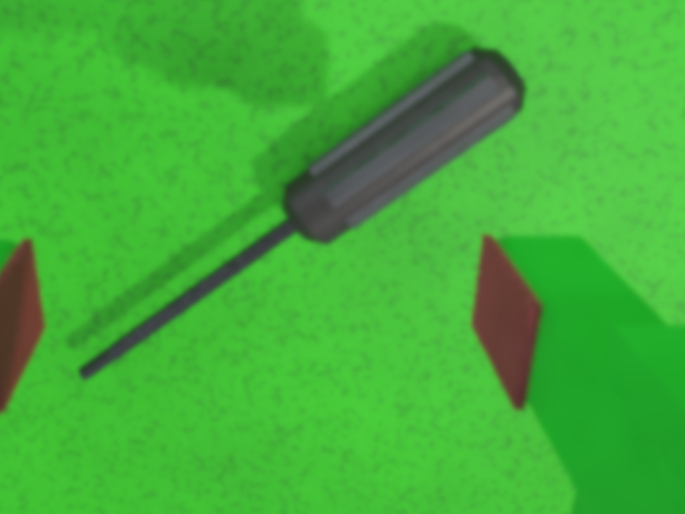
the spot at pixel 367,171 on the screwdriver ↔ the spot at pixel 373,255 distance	1.3 inches.
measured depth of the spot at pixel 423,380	7.1 inches.
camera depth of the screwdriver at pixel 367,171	5.3 inches.
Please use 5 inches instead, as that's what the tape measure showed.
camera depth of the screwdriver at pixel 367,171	5 inches.
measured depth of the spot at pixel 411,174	5.1 inches.
